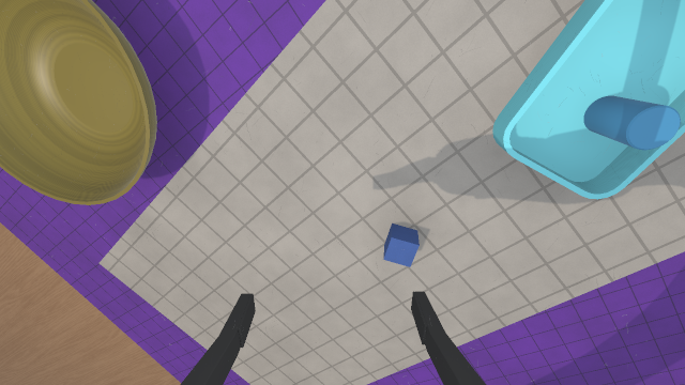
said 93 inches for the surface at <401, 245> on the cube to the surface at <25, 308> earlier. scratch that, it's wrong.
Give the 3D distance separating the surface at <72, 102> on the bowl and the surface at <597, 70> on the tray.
15.8 inches.
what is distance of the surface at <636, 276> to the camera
9.7 inches.
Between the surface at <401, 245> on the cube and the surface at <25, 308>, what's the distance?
95.5 inches.
